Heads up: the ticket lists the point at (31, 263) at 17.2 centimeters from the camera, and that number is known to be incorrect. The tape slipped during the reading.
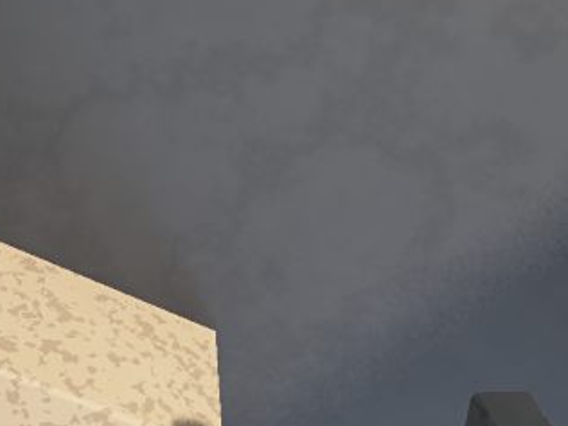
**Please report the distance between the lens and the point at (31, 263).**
Its depth is about 15.2 centimeters.

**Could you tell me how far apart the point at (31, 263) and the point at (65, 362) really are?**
2.9 centimeters

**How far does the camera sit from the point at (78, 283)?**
Depth: 15.5 centimeters.

